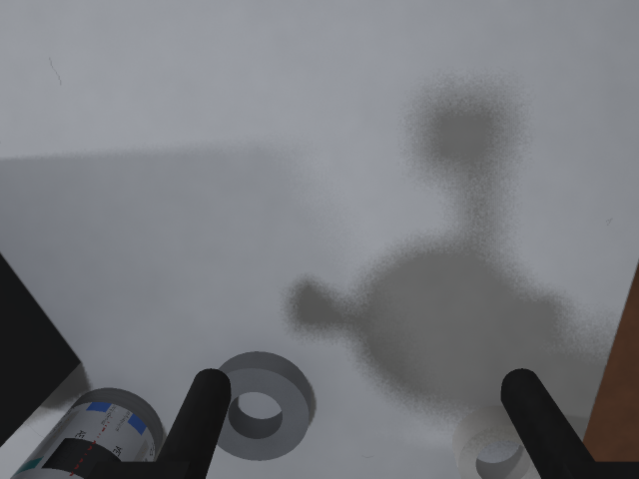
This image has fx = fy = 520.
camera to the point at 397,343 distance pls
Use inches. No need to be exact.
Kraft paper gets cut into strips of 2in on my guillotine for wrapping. 12in
